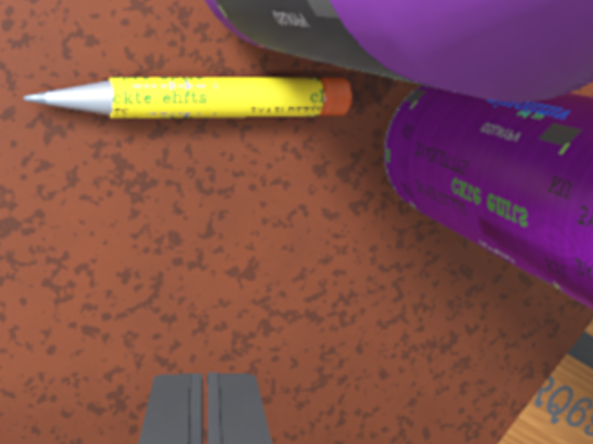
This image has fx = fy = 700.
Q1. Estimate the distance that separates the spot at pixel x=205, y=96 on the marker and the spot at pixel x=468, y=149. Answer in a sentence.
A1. My estimate is 8.1 cm.

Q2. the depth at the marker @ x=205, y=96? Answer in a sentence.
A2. The marker @ x=205, y=96 sits about 21.8 cm away.

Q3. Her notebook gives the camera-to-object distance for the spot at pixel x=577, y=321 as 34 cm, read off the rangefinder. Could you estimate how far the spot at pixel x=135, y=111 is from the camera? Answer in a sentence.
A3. It's 22.8 cm away.

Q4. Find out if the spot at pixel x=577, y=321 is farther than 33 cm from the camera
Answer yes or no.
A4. yes

